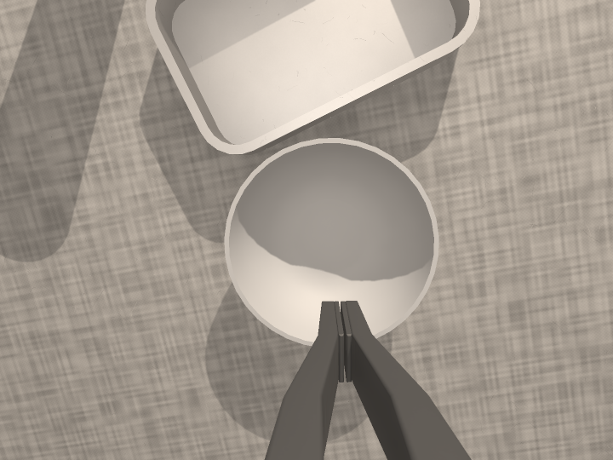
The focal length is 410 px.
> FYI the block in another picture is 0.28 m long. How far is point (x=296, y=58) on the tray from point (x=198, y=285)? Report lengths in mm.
183 mm
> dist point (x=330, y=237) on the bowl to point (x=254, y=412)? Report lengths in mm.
159 mm
